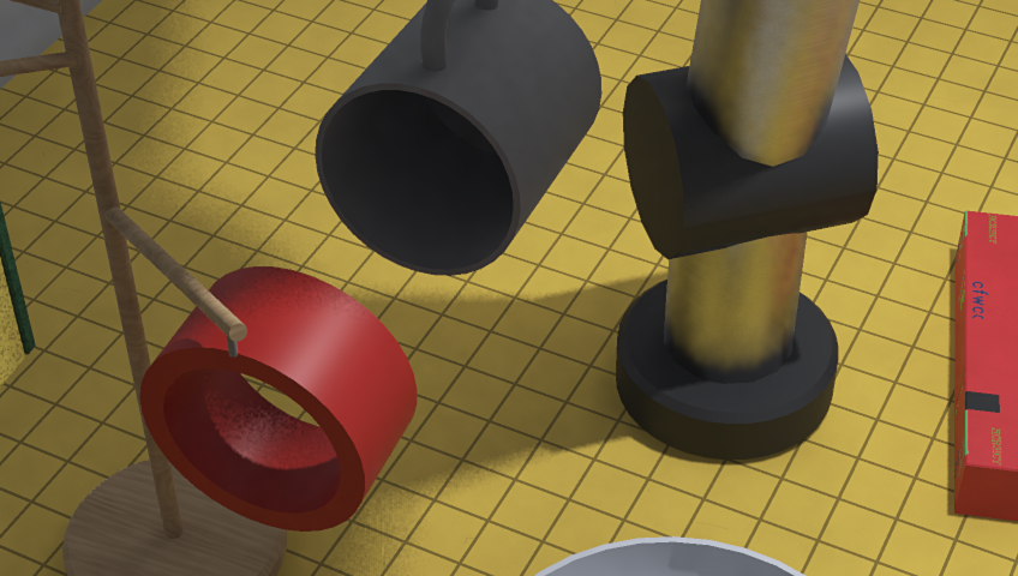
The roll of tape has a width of 9.3 cm.
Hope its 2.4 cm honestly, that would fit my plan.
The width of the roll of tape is 9.3 cm.
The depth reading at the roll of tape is 69 cm.
